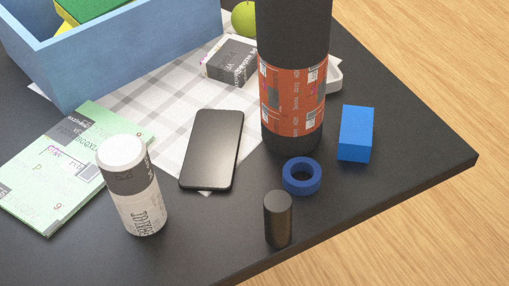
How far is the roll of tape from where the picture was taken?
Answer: Roughly 0.65 m.
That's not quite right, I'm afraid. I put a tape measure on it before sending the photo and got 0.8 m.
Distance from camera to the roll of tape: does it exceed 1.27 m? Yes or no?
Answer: No
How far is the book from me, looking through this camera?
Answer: 0.83 m.
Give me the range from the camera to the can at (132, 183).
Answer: Depth: 0.66 m.
